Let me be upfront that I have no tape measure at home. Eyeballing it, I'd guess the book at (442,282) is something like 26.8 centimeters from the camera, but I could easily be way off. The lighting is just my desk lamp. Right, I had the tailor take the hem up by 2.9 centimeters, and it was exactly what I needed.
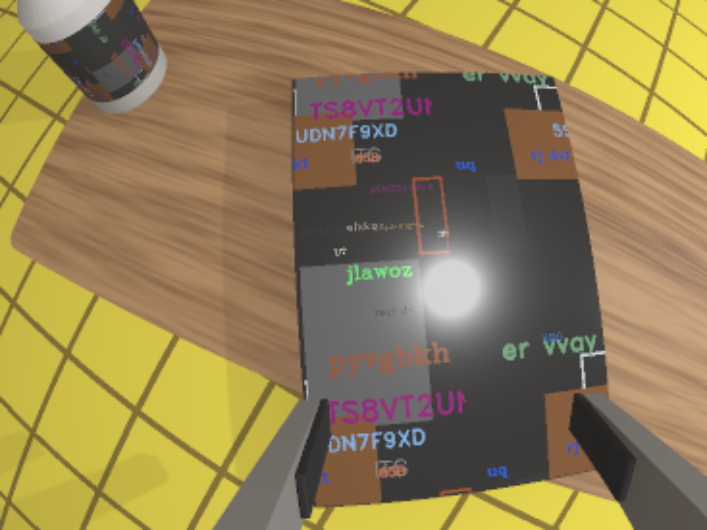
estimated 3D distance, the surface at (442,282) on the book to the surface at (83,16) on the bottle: 22.6 centimeters
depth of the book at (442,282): 20.6 centimeters
